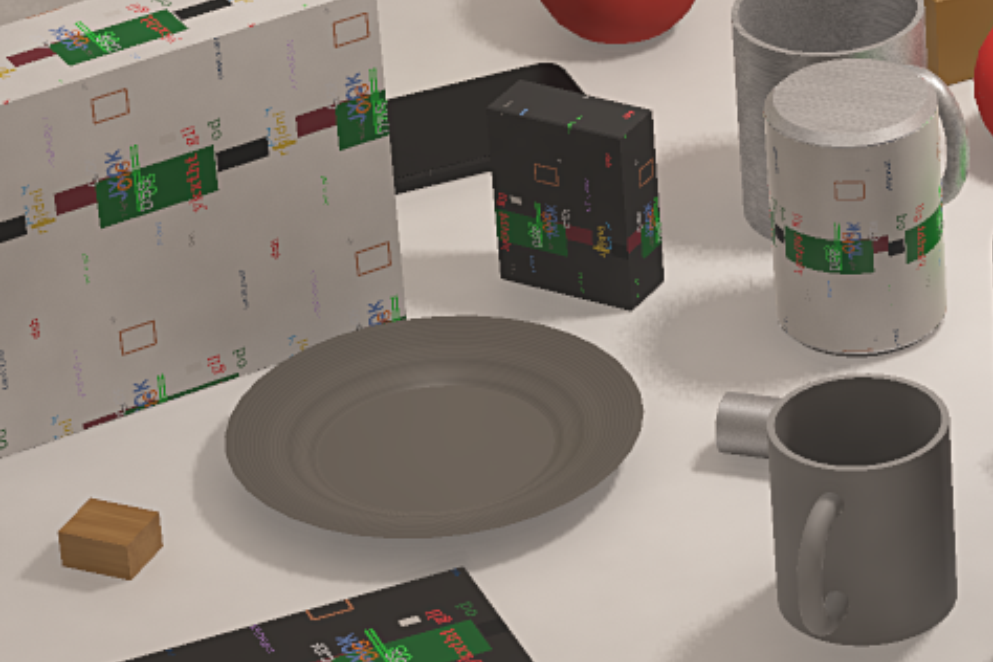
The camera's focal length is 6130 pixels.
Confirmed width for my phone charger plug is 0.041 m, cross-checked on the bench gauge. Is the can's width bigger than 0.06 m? yes
